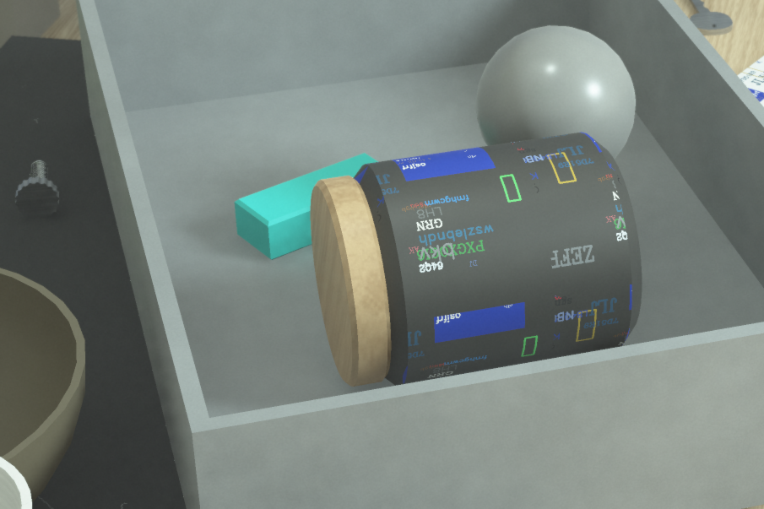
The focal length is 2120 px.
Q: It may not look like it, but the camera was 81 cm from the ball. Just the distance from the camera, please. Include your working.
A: Depth ≈ 81.0 cm (from the question)
There's nothing to calculate: the depth is 81.0 cm.
